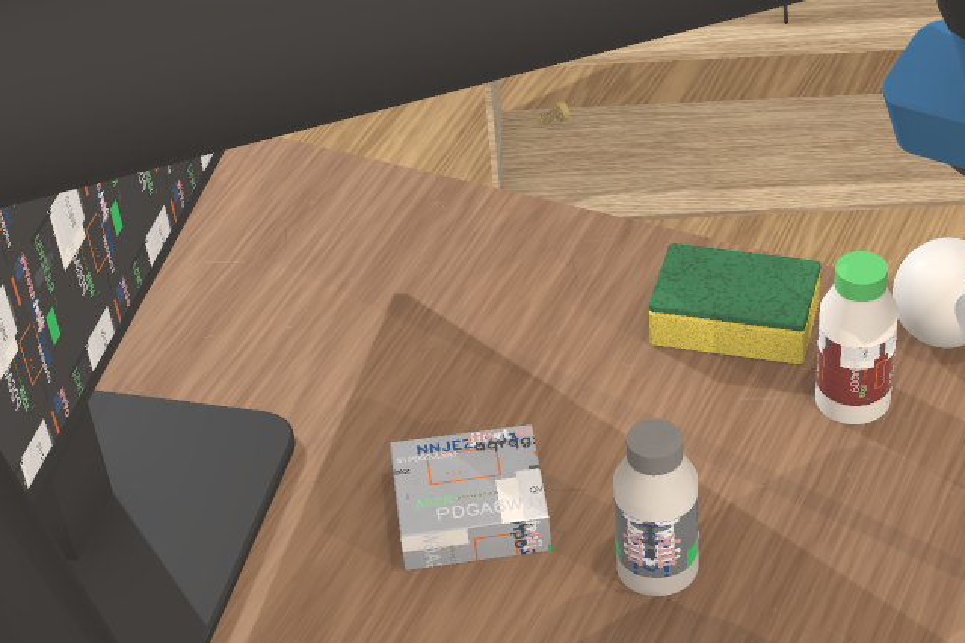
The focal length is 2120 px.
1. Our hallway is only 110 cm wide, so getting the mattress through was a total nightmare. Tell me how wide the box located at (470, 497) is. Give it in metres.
0.082 metres
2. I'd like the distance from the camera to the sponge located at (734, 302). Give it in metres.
1.295 metres
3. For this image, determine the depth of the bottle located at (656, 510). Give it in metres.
1.126 metres
